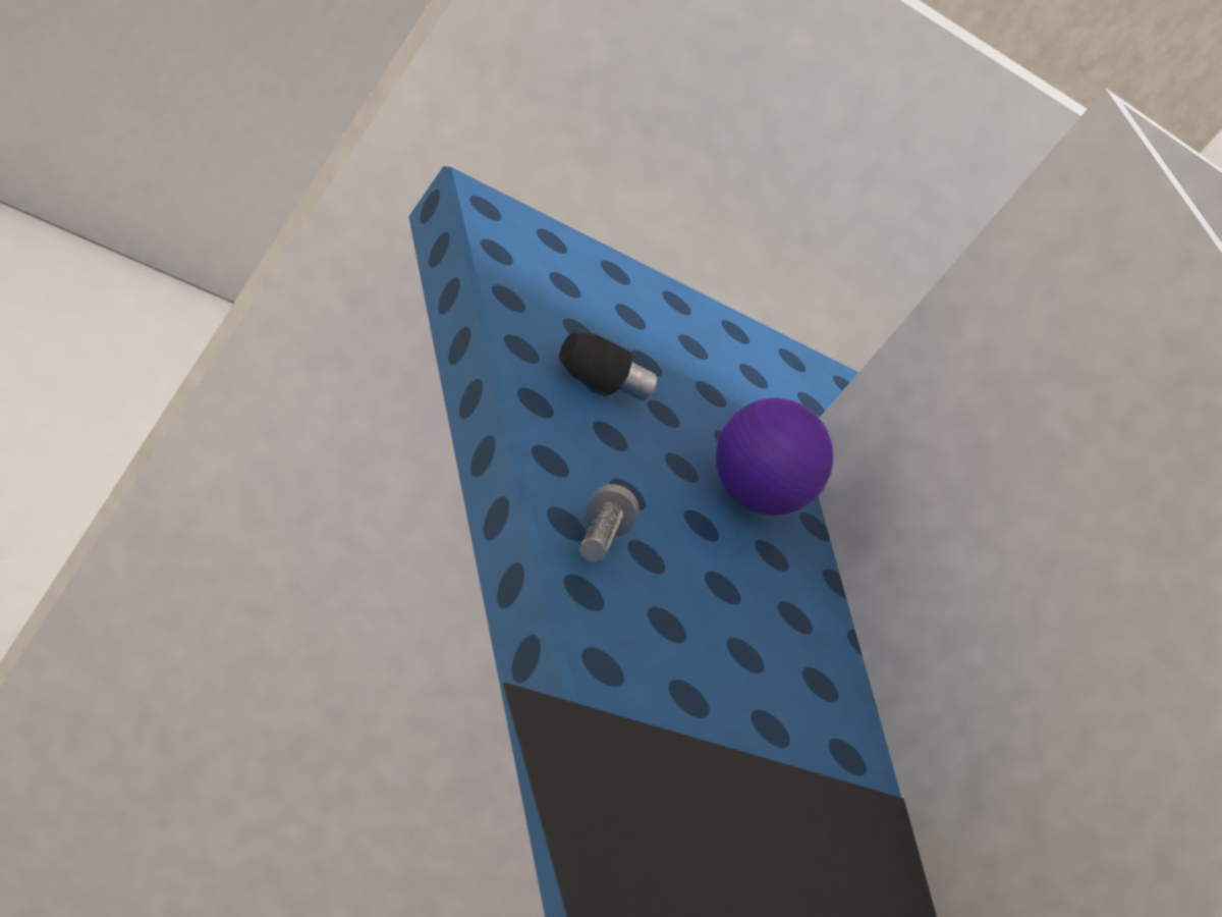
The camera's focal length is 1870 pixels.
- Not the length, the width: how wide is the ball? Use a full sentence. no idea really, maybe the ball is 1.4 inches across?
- For the ball, the width is 1.5 inches.
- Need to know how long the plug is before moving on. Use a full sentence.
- The overall length of the plug works out to 1.4 inches.
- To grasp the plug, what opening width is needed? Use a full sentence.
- In reality, the plug is 0.6 inches wide.
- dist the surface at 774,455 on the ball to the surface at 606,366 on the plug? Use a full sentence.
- The straight-line distance between the surface at 774,455 on the ball and the surface at 606,366 on the plug is 2.5 inches.
